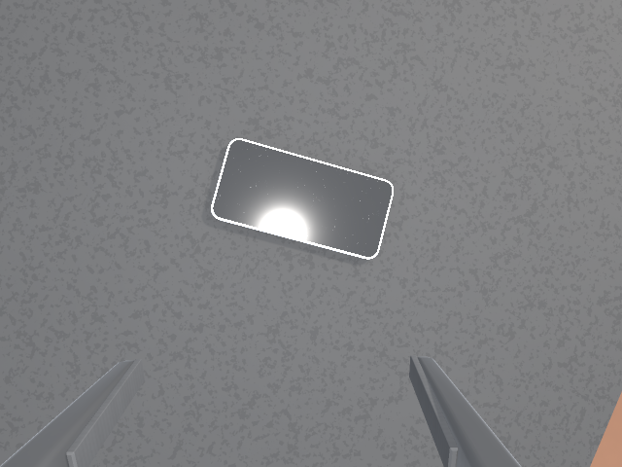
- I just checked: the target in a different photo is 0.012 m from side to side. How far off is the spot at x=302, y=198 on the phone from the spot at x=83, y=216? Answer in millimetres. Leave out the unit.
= 196
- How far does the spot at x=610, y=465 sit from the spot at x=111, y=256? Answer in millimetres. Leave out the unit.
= 650
